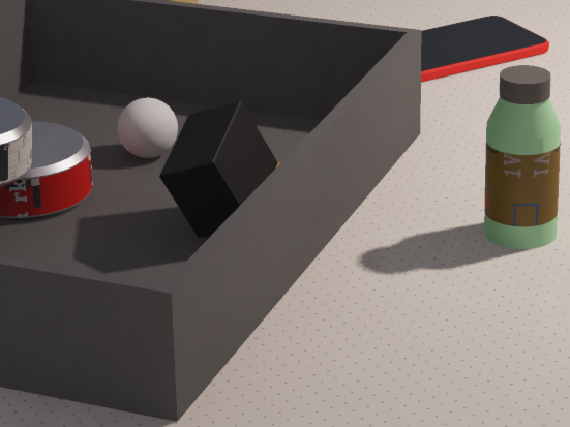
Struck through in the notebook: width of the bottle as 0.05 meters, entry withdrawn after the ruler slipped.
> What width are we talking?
0.04 meters
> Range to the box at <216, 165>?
1.22 meters
